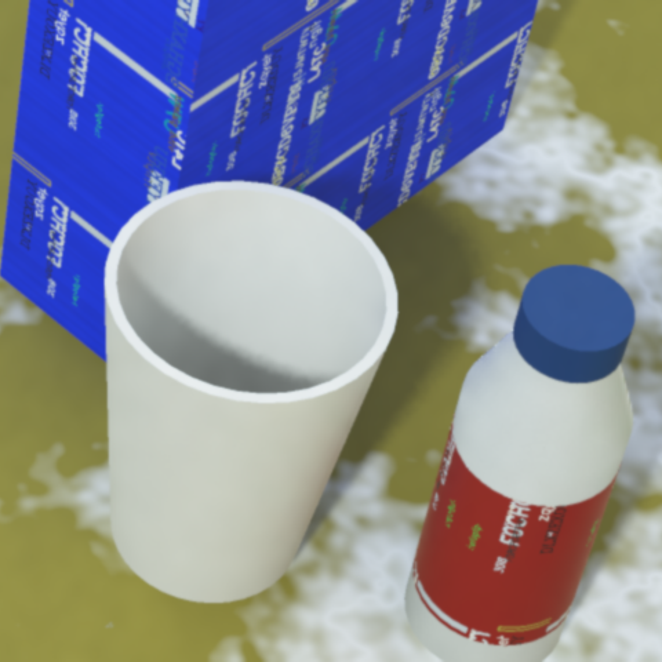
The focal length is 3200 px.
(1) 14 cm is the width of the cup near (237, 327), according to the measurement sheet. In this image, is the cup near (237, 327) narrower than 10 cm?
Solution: nope
